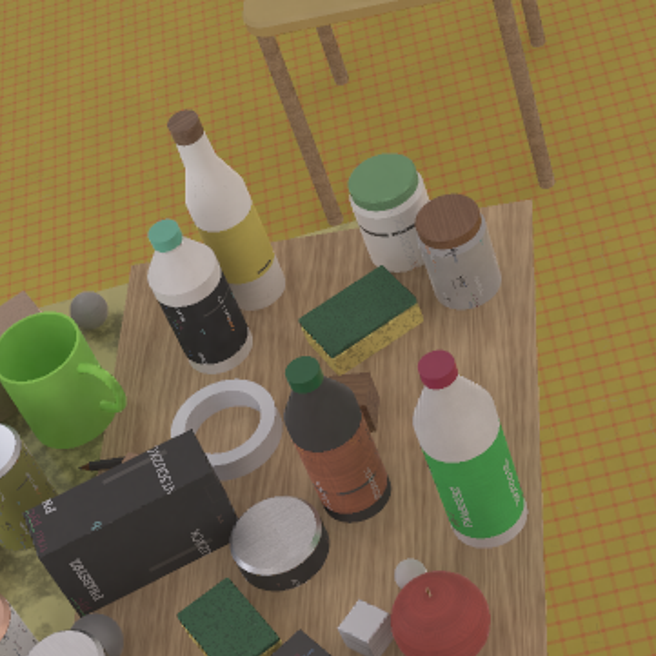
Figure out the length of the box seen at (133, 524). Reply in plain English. Around 0.17m, longest side.
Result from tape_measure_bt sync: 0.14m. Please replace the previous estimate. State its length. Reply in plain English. From what you told me, 0.14m.
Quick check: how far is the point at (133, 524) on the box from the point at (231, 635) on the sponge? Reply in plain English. I get 0.11m.
